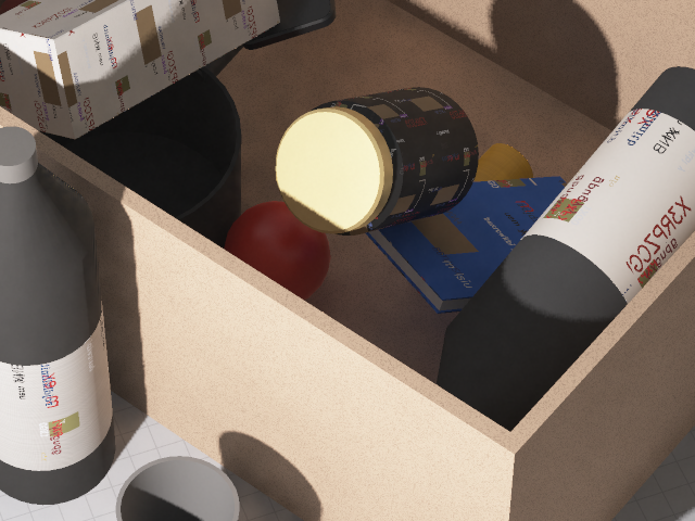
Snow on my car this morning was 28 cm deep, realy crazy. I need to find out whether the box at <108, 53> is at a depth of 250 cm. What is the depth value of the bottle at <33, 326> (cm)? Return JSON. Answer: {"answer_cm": 183}
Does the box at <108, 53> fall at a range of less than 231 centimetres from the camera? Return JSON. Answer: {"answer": true}
